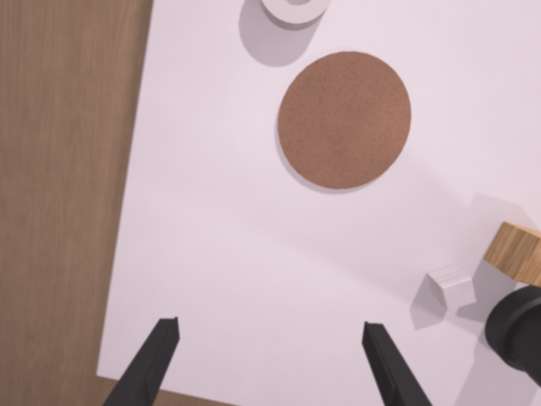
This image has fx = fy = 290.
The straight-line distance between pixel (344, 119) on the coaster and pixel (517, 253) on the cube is 176 millimeters.
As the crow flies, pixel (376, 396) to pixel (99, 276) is 1131 millimeters.
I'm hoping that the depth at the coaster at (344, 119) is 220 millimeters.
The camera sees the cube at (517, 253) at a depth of 234 millimeters.
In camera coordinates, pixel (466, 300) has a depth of 250 millimeters.
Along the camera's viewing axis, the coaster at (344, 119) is 225 millimeters out.
